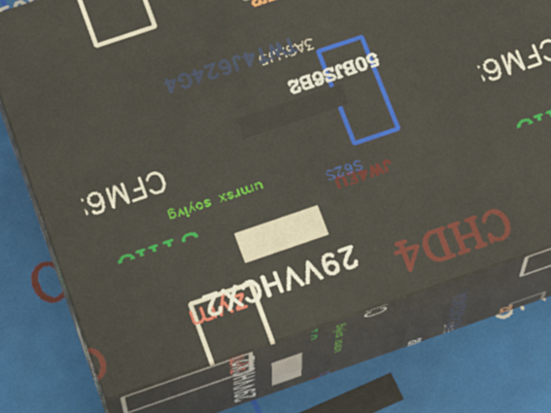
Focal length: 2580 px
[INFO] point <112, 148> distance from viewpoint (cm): 84.5
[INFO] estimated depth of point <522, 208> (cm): 83.8
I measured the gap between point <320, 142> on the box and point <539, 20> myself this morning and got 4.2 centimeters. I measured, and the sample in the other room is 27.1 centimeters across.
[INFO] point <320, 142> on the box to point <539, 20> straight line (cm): 4.2
